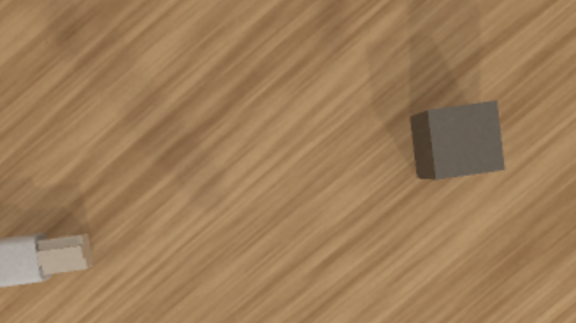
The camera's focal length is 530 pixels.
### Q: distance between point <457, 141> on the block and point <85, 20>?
0.131 m.

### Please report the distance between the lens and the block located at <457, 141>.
0.167 m.

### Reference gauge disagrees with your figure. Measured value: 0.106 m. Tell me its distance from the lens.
0.106 m.

